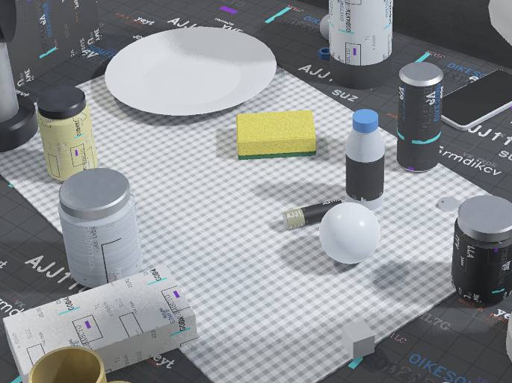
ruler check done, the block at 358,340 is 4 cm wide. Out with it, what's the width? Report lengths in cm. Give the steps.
Actual size = 4.0 cm (your figure)
No estimate is needed, so the answer is 4.0 cm.
